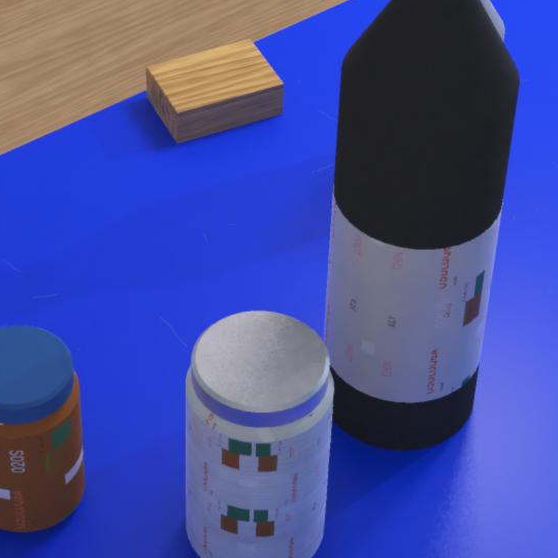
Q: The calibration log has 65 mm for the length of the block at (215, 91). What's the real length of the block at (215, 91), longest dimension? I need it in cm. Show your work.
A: Actual span = 6.5 cm (given)
There's nothing to calculate: the length is 6.5 cm.
